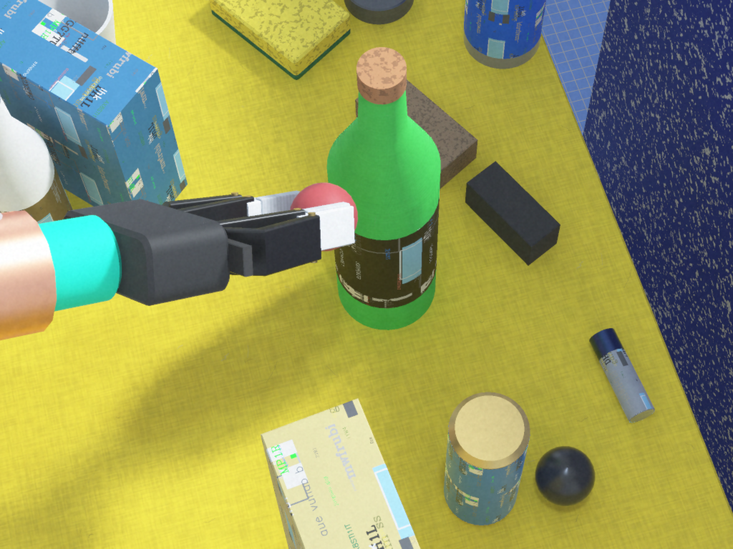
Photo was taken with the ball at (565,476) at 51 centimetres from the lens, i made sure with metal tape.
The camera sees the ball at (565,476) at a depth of 51 centimetres.
